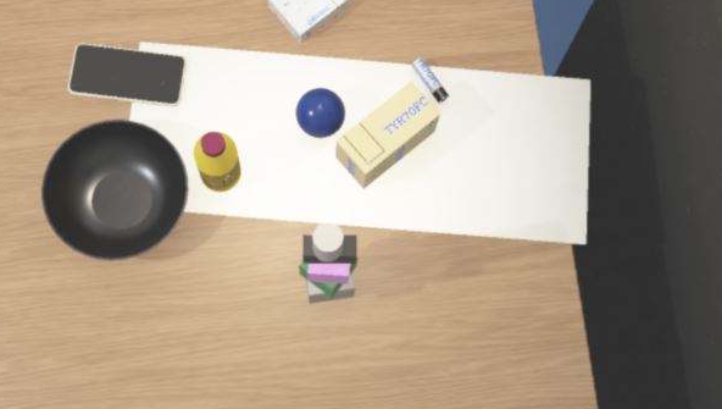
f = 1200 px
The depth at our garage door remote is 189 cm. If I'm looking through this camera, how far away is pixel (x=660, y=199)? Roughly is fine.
Roughly 172 cm.
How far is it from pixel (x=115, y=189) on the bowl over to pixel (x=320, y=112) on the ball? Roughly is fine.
Looks like 29 cm.
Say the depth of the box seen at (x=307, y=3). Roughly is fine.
The depth is 163 cm.
